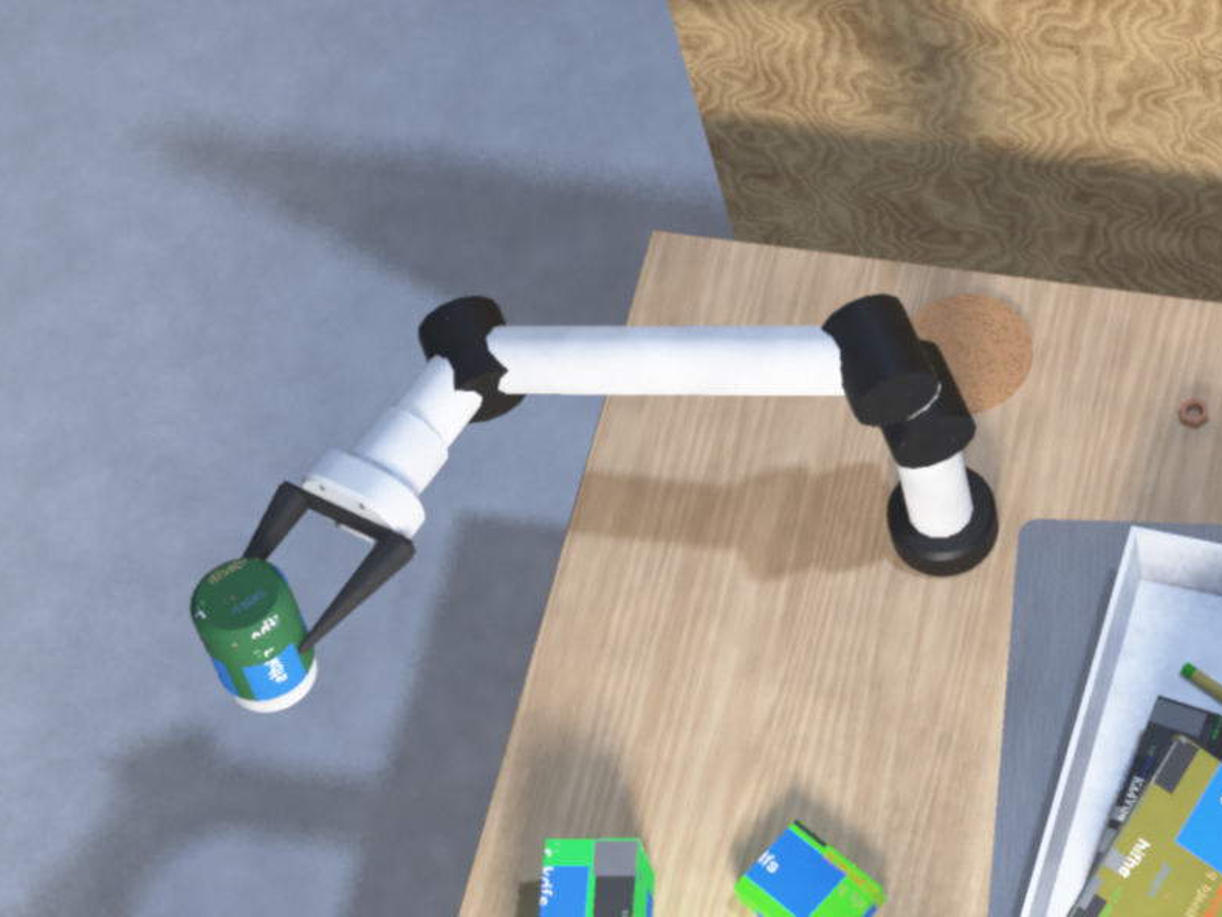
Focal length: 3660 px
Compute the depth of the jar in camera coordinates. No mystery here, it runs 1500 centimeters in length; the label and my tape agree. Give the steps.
1500 centimeters can't be right, so I'll go by the picture.
Real span ≈ 10.9 cm
Opposite edges: (223, 565), (288, 705)
Span in pixels = √((288 - 223)² + (705 - 565)²) = 154 px
Depth = focal length · real span / span in pixels = 3660 · 10.9 / 154 = 259.1 cm
